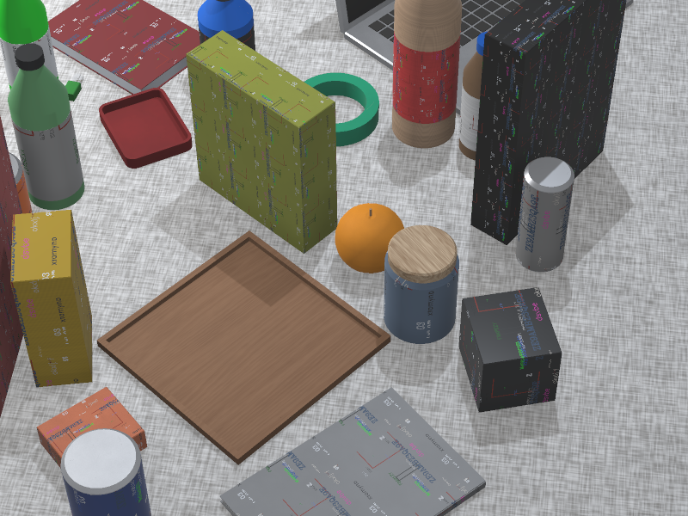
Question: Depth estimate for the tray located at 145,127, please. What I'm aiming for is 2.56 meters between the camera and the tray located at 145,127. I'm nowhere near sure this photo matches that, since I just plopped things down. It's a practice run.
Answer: Roughly 1.94 meters

